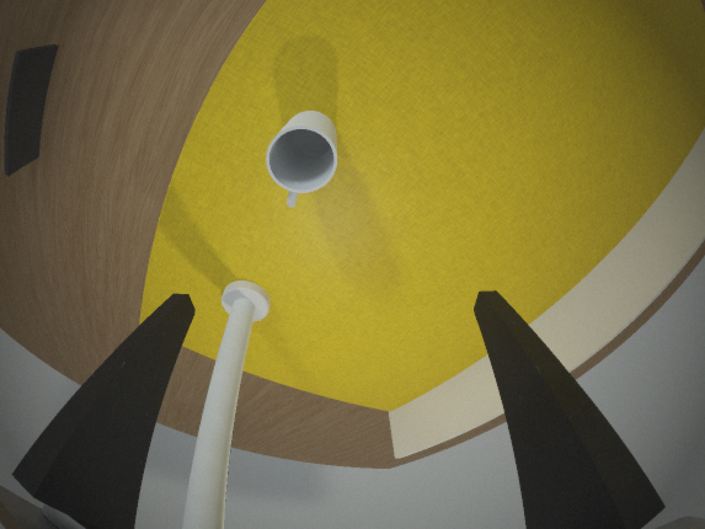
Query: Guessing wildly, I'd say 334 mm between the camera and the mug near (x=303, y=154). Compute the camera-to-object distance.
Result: 337 mm
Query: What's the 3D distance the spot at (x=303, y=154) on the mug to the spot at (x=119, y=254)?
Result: 1542 mm
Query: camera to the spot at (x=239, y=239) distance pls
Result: 412 mm
